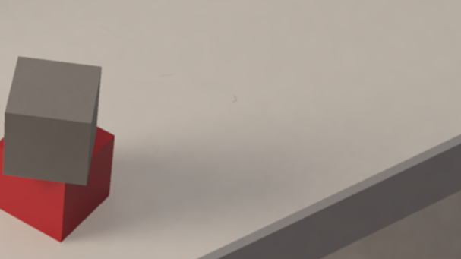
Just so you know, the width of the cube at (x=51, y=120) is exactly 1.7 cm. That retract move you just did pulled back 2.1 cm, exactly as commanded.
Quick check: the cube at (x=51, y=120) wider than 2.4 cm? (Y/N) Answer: N
